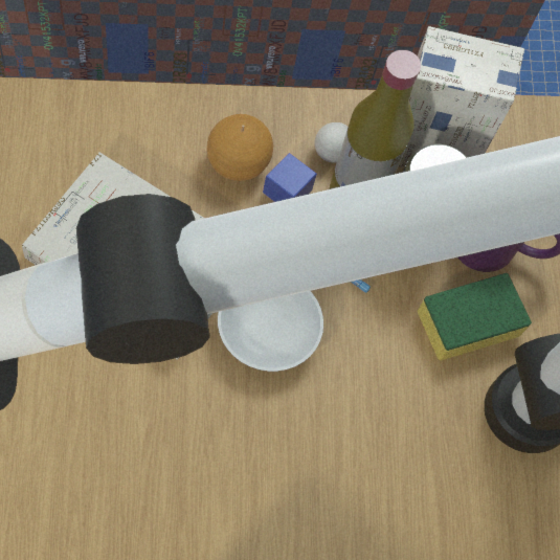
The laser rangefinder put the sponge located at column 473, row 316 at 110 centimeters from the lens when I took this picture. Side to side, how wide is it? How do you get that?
Distance ≈ 110.0 cm (as stated)
Edge pixels: (464, 284), (483, 346)
Size in pixels = √((483 − 464)² + (346 − 284)²) = 65 px
Focal length ≈ 1080 px
Real size = distance × size in pixels ÷ focal length = 110.0 × 65 ÷ 1080 = 6.6 cm
